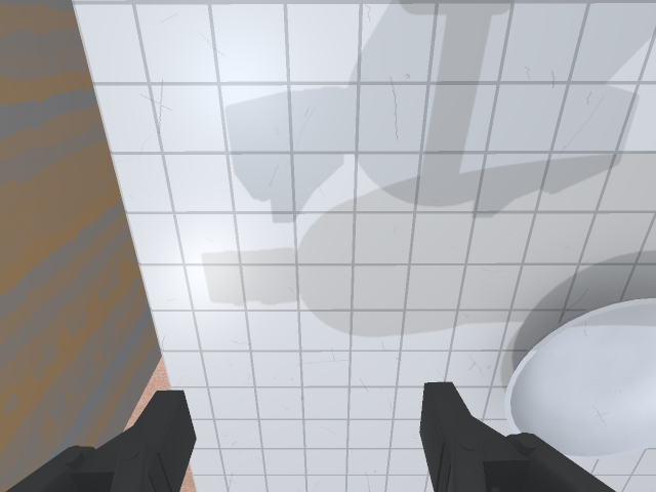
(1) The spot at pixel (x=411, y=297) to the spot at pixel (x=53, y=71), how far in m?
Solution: 0.592
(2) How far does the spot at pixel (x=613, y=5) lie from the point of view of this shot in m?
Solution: 0.142
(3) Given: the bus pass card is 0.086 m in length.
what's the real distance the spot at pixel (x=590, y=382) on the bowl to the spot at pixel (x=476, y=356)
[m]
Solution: 0.066
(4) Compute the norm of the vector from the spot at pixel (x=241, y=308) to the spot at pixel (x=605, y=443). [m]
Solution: 0.215
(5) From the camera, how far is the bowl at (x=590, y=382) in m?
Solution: 0.221
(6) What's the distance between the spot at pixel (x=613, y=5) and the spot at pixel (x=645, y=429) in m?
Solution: 0.215
